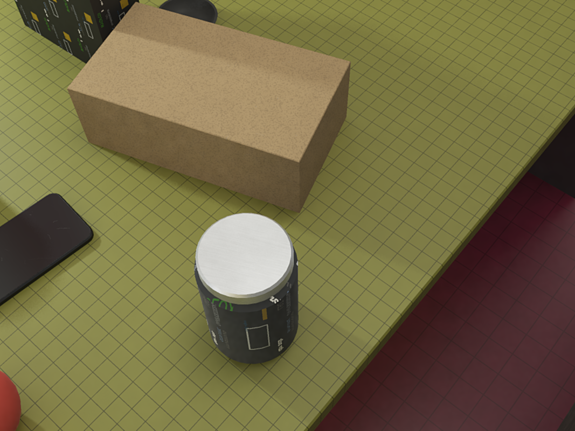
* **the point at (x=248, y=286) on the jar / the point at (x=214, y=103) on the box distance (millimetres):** 238
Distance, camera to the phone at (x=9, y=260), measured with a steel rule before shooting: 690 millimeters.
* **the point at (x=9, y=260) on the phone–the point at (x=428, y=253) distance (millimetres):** 417
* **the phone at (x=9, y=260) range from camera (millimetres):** 690
